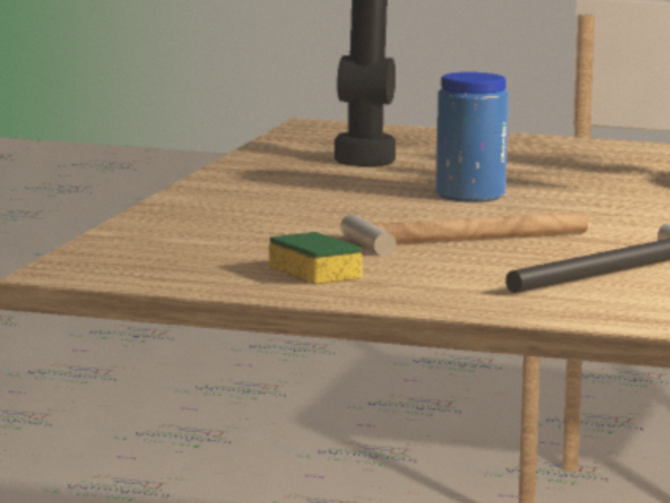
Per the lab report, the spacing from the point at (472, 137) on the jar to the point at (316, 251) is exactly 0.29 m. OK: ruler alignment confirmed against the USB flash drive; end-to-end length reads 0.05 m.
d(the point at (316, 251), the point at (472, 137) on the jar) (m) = 0.29
